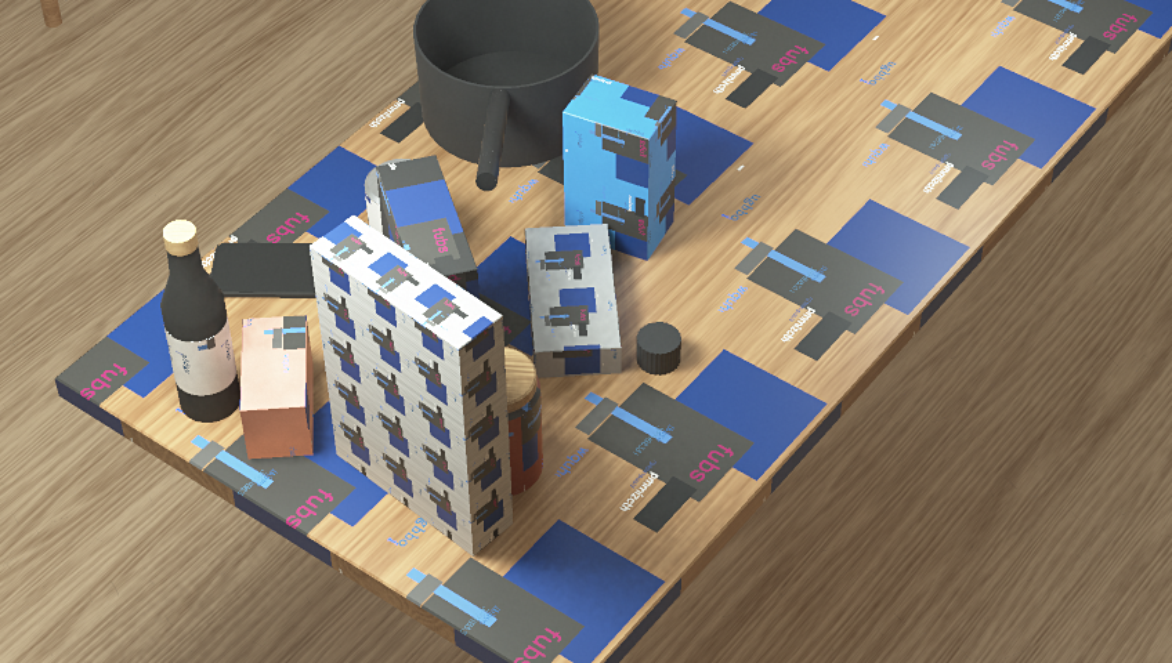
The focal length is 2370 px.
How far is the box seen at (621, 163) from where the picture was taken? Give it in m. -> approx. 2.38 m
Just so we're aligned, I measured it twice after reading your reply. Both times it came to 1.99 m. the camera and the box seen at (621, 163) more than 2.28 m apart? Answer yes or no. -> no
